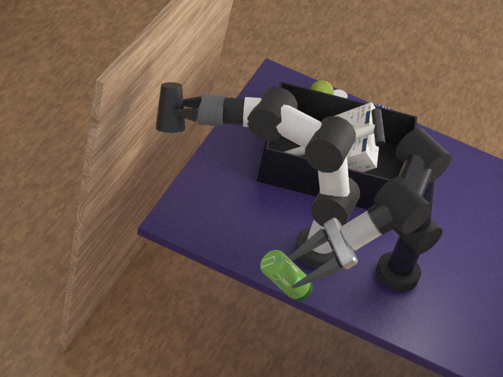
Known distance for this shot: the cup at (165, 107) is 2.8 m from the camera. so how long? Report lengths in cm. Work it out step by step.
Distance from the camera ≈ 280.0 cm, as given
Edge pixels: (170, 82), (170, 132)
Size in pixels = 132 − 82 = 50 px
Focal length ≈ 1160 px
Physical size = distance from the camera × size in pixels ÷ focal length = 280.0 × 50 ÷ 1160 = 12.1 cm
